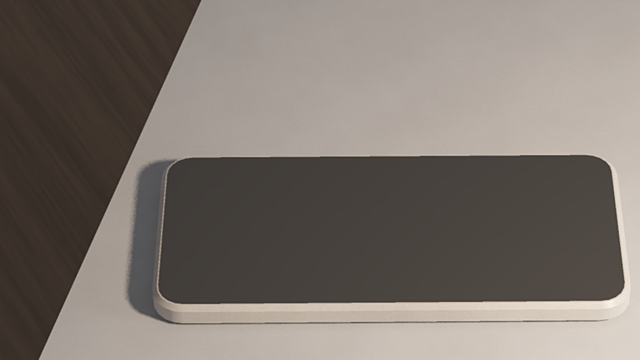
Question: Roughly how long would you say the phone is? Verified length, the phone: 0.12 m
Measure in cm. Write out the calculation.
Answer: Real span ≈ 12.0 cm, as given
No estimate is needed, so the answer is 12.0 cm.
